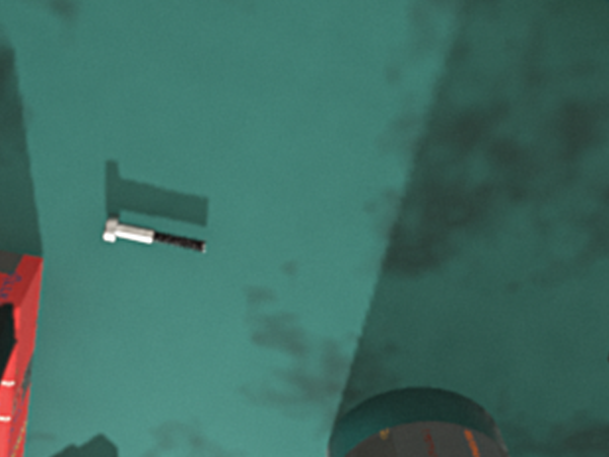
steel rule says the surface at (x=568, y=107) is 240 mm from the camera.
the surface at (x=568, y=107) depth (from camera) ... 240 mm
